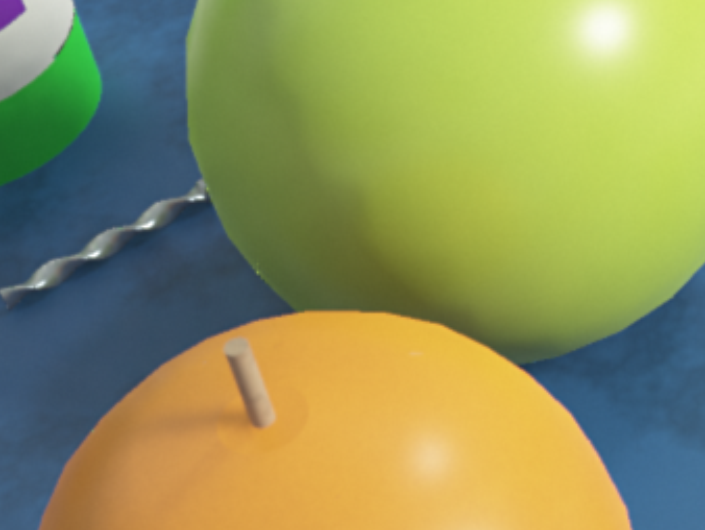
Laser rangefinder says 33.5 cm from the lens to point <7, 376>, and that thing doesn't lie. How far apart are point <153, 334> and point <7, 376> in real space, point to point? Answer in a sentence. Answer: Measured point to point, point <153, 334> and point <7, 376> are 2.2 cm apart.
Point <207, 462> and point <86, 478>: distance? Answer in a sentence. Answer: Going straight from point <207, 462> to point <86, 478> covers 1.6 cm.
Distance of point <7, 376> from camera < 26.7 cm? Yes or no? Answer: No
